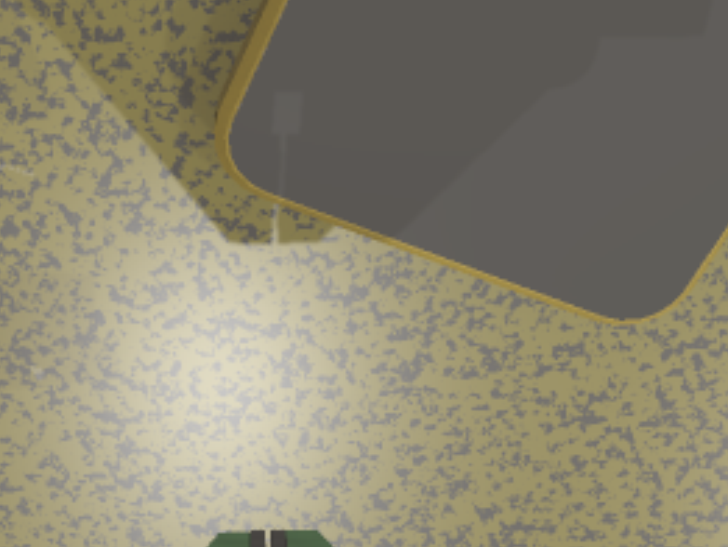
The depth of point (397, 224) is 17.6 cm.
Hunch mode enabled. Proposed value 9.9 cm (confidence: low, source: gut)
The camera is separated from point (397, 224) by 17.6 cm.
